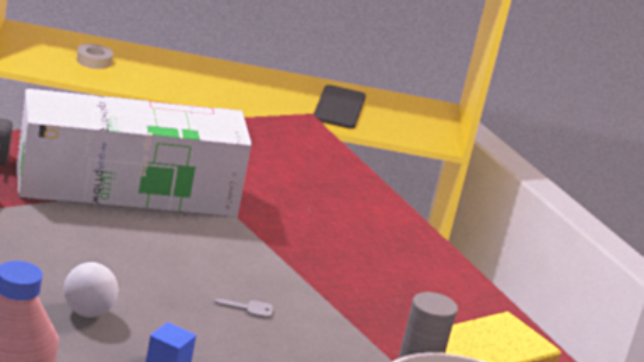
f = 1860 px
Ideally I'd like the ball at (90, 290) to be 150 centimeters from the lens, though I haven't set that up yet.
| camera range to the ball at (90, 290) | 149 centimeters |
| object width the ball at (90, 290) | 4 centimeters |
